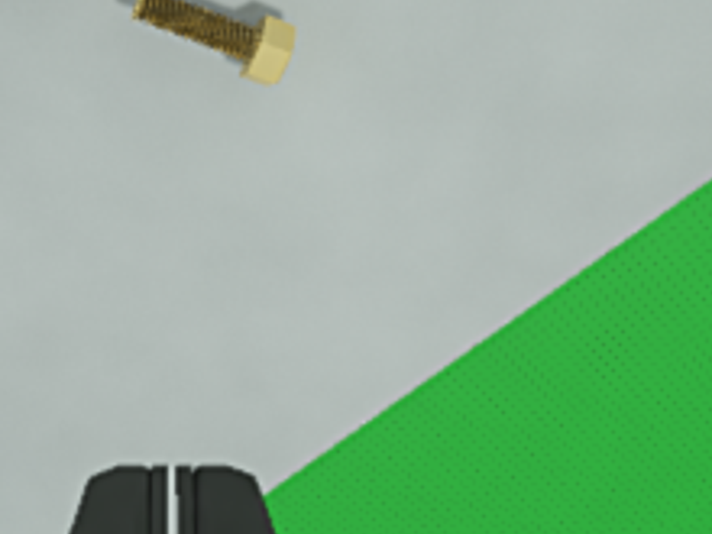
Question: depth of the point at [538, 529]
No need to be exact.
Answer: 148 cm

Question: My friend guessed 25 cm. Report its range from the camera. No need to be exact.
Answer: 148 cm

